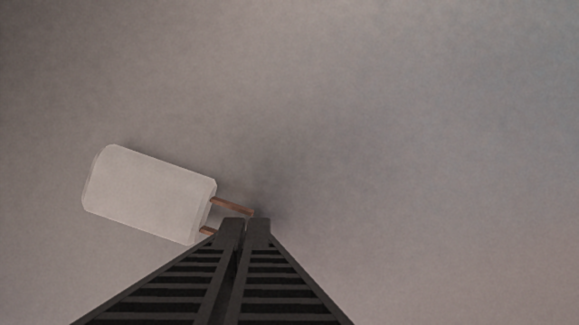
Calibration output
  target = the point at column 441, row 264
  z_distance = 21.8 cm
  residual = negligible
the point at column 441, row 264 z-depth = 21.8 cm
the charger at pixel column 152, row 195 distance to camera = 19 cm
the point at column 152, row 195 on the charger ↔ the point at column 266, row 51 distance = 8.9 cm
